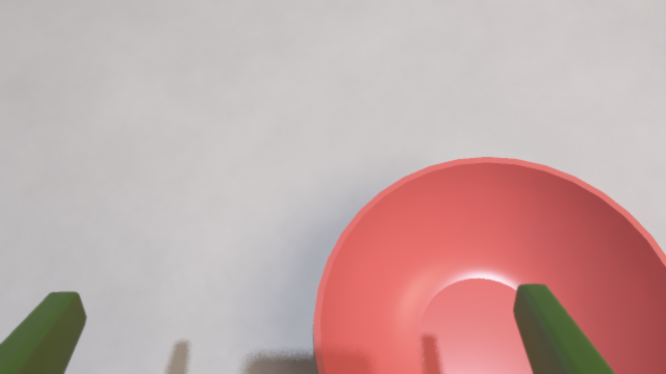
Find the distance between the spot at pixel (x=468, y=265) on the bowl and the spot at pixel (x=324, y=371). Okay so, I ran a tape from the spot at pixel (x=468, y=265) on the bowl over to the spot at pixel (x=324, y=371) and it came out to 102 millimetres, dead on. 102 millimetres
